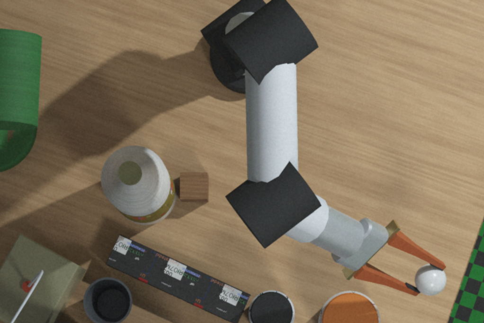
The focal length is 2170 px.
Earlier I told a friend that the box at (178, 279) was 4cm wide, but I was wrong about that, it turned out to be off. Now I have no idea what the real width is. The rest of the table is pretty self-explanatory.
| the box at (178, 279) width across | 5cm. |
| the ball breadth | 4cm. |
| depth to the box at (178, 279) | 305cm. |
